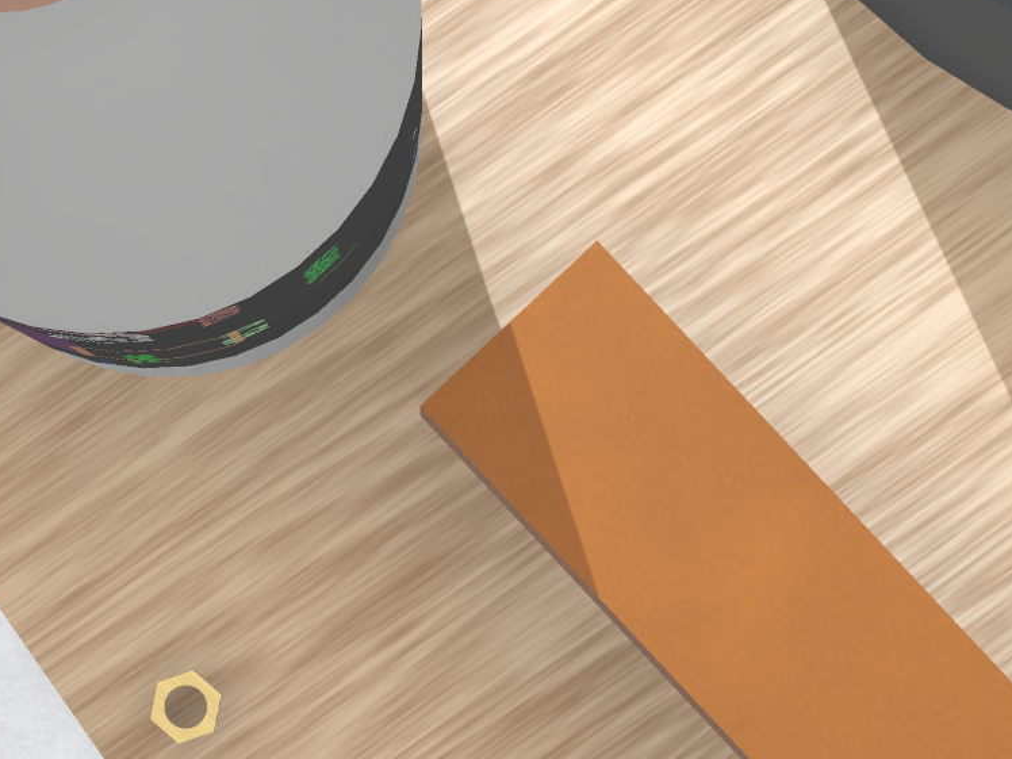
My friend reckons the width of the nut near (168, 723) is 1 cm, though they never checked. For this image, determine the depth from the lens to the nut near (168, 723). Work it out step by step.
Actual size ≈ 1.1 cm
Opposite edges: (150, 718), (221, 694)
Apparent size = √((221 - 150)² + (718 - 694)²) = 75 px
Focal length ≈ 4650 px
Depth = focal length × actual size / apparent size = 4650 × 1.1 / 75 = 68.2 cm
